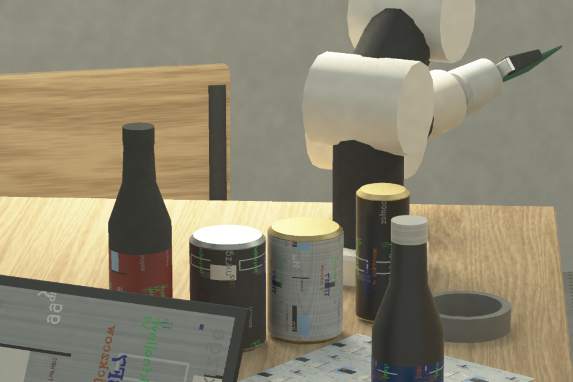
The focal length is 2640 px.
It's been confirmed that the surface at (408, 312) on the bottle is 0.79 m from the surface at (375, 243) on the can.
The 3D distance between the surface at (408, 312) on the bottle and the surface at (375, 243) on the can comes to 0.79 m.
